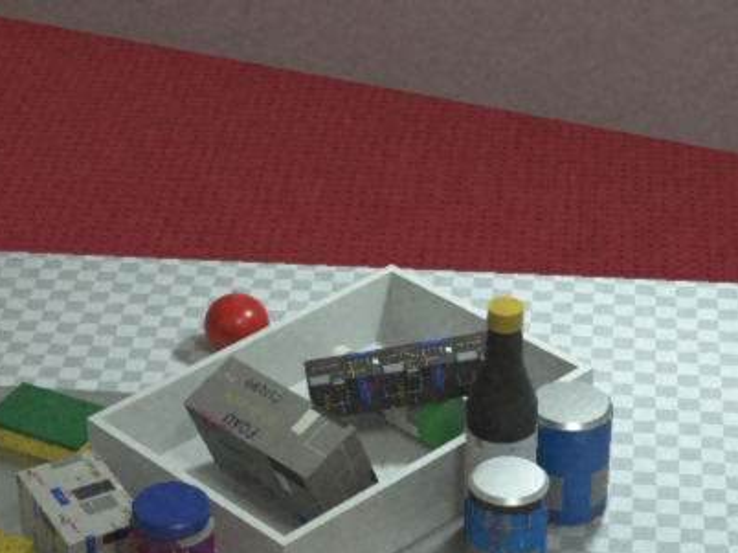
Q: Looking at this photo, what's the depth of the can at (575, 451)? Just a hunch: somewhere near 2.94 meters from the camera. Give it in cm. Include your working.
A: Physical size ≈ 6.2 cm
Endpoints: (536, 453), (608, 453)
Size in the image = 608 - 536 = 72 px
Focal length ≈ 2280 px
Depth = focal length * physical size / size in the image = 2280 * 6.2 / 72 = 196.3 cm
